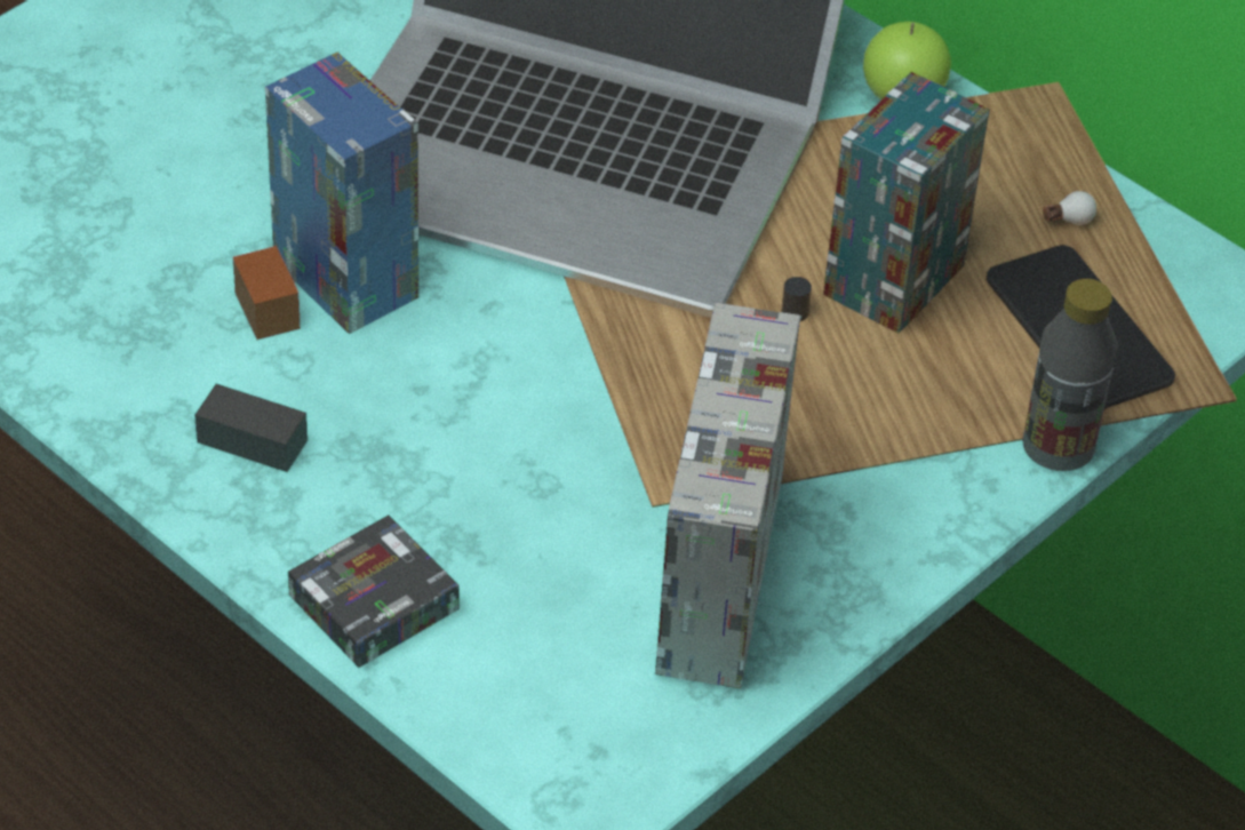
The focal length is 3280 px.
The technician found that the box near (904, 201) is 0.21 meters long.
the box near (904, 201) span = 0.21 meters
